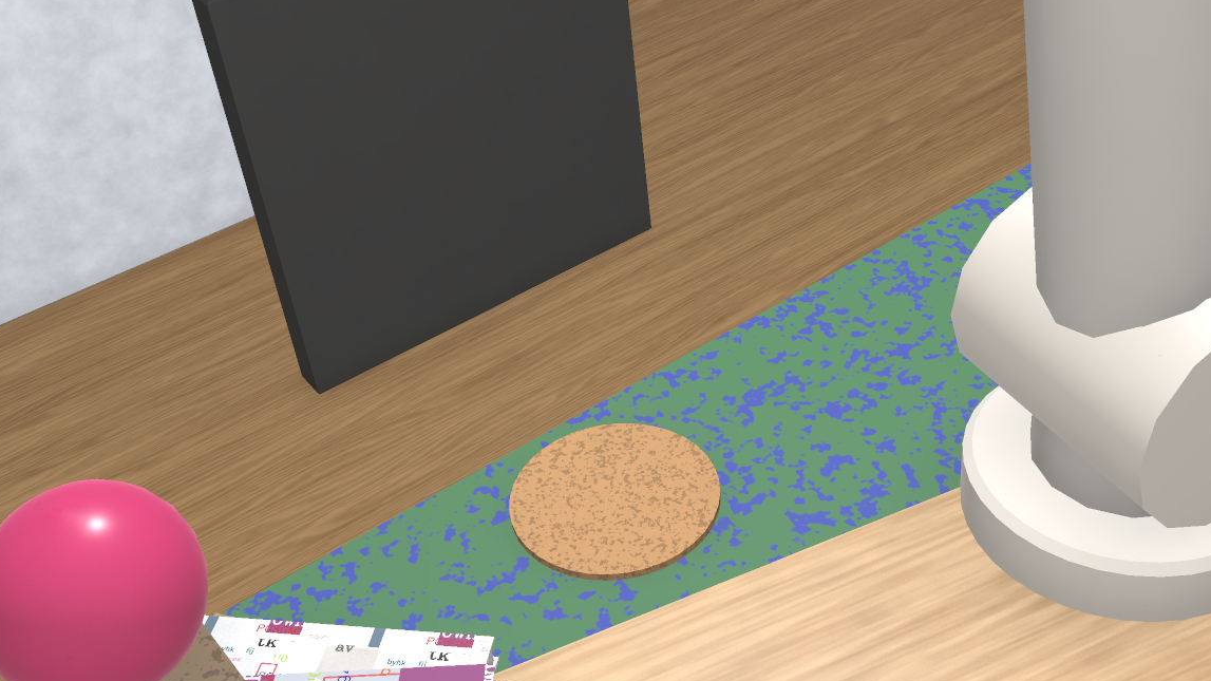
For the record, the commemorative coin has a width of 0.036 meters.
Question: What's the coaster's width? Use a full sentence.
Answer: Edge to edge, the coaster spans 0.1 meters.

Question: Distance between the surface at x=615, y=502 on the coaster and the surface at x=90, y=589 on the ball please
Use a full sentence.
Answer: A string stretched from the surface at x=615, y=502 on the coaster to the surface at x=90, y=589 on the ball would measure 0.318 meters.

